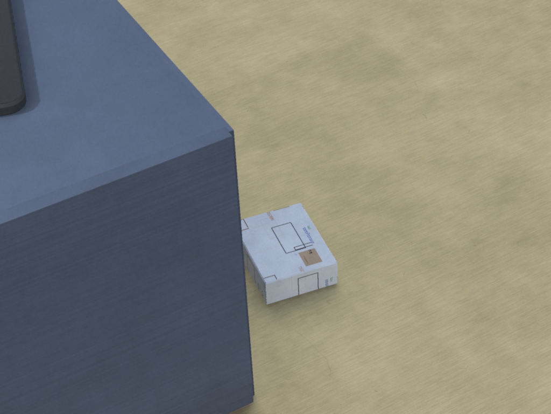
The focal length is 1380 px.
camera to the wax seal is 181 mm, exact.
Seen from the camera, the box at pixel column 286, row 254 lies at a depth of 1001 mm.
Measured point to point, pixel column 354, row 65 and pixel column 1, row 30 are 430 mm apart.
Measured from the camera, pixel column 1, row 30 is 851 mm away.
